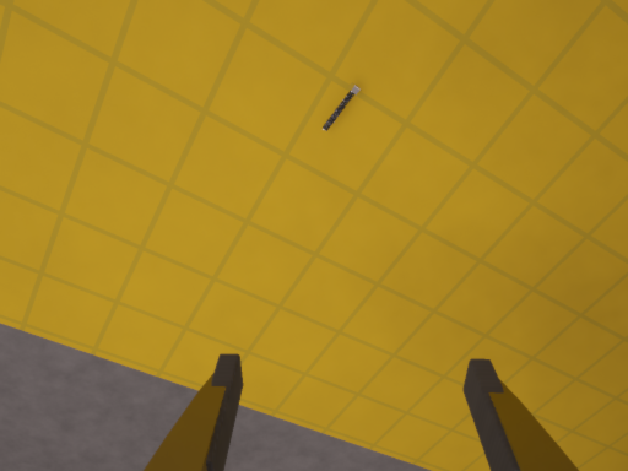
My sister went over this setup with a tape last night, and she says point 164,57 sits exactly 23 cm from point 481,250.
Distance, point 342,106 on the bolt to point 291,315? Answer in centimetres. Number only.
15.6
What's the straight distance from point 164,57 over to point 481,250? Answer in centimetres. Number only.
23
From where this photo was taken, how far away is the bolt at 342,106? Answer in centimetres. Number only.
23.6
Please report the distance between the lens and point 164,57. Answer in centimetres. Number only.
22.4
